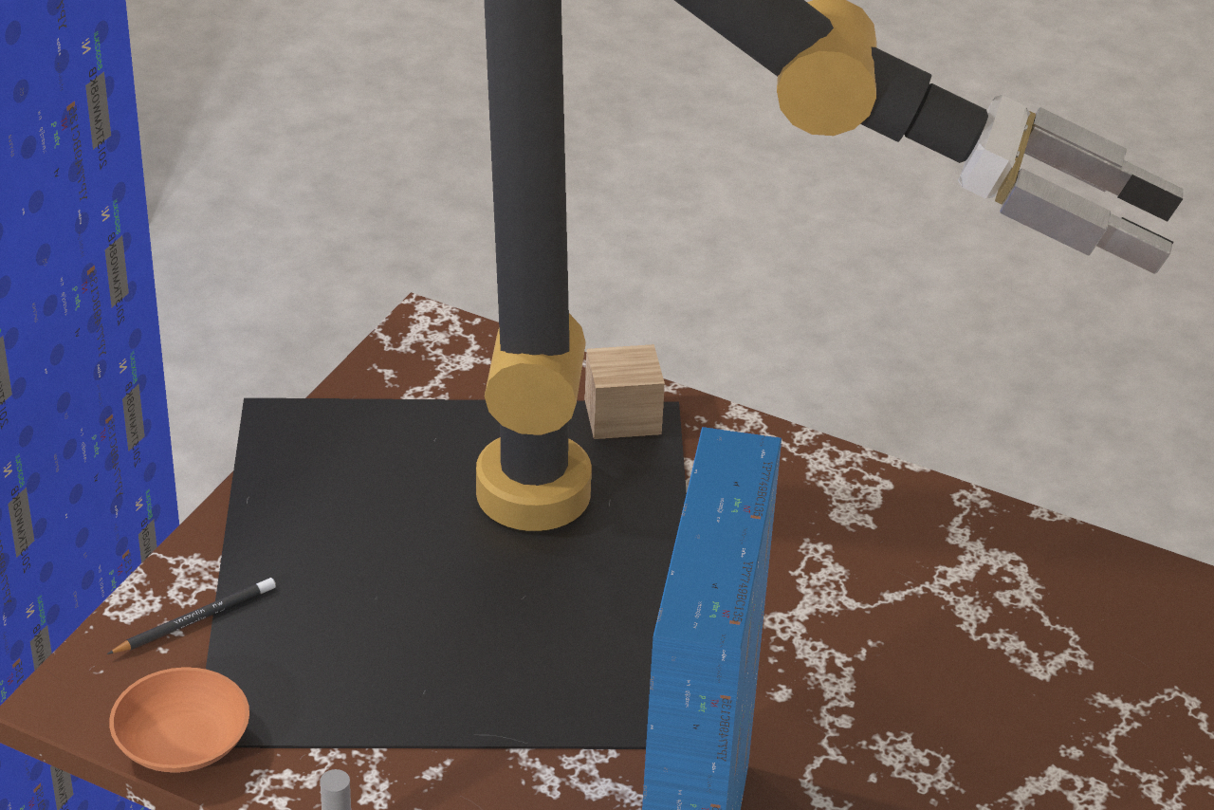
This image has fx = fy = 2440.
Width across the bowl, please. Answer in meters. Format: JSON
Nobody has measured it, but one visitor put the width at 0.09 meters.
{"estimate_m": 0.1}
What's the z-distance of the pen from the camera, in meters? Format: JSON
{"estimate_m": 1.85}
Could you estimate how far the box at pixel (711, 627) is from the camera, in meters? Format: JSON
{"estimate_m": 1.43}
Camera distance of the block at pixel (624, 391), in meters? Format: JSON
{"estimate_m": 2.01}
